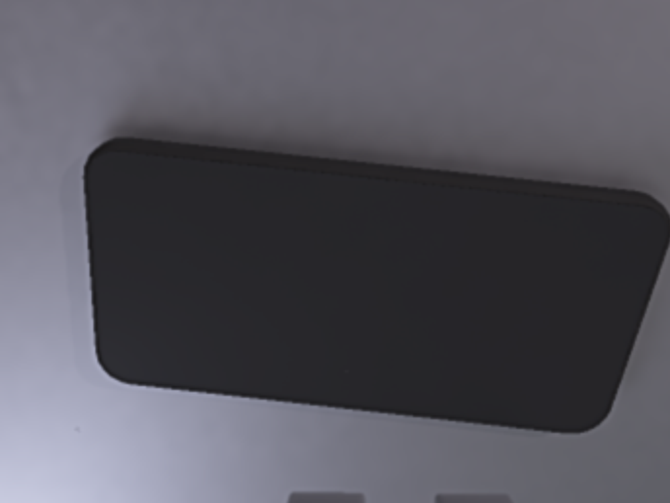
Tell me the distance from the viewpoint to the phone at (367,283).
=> 0.196 m
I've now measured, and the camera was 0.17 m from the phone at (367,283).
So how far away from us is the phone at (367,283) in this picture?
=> 0.17 m
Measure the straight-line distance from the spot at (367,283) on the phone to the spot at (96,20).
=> 0.081 m
